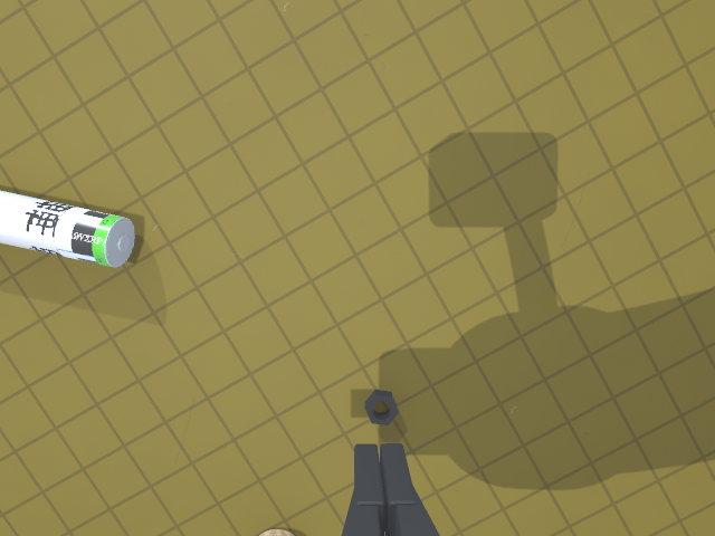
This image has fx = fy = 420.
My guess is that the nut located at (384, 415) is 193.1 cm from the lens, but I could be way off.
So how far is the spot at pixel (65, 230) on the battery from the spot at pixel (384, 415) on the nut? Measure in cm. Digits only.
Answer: 15
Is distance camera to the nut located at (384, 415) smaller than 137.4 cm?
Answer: Yes.
